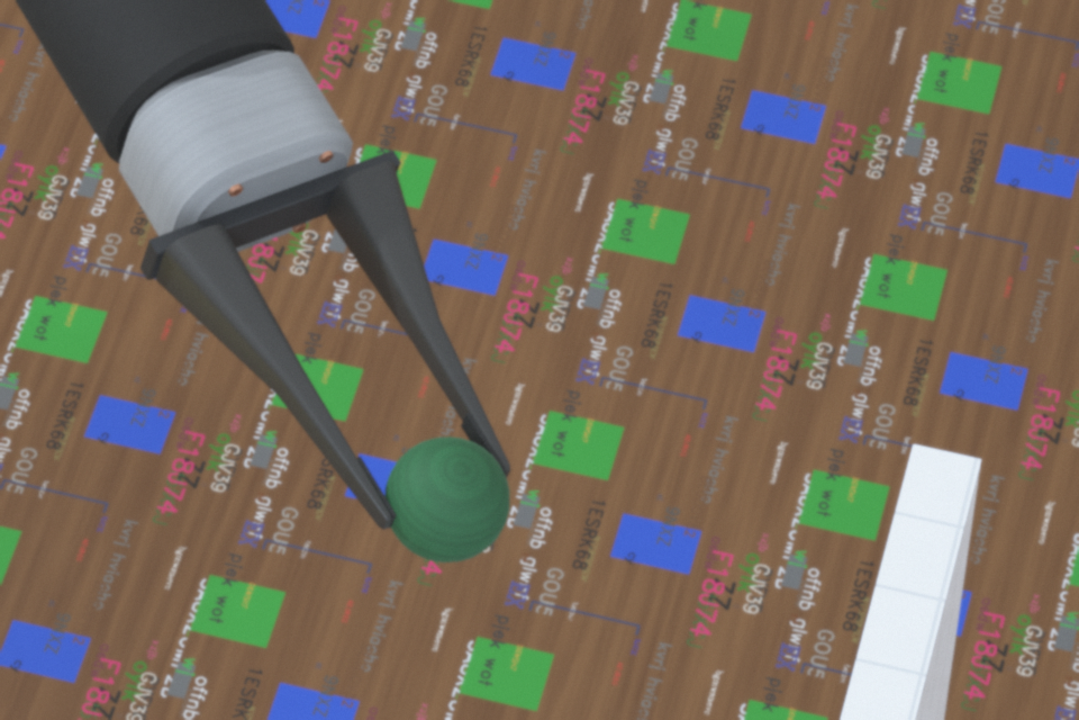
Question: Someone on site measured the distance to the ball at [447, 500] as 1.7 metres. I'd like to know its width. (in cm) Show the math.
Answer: Distance from the camera = 170.0 cm, as given
Edge pixels: (394, 510), (508, 487)
Size in pixels = √((508 − 394)² + (510 − 487)²) = 116 px
Focal length ≈ 4560 px
Physical size = distance from the camera × size in pixels / focal length = 170.0 × 116 / 4560 = 4.3 cm
